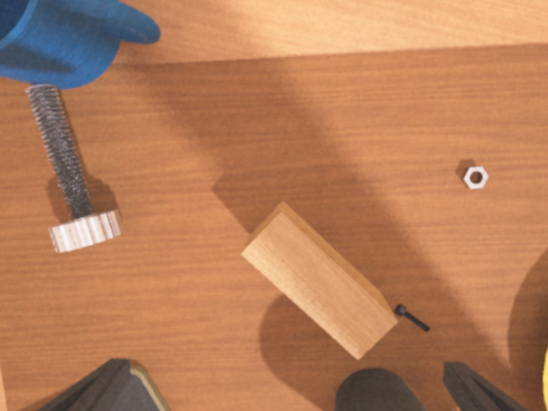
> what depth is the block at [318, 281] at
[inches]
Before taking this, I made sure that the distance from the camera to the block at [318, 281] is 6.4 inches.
6.4 inches.
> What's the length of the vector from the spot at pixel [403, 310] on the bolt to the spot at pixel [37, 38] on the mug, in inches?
7.4 inches.
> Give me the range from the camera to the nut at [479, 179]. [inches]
7.3 inches.
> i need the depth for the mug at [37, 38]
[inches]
5.4 inches.
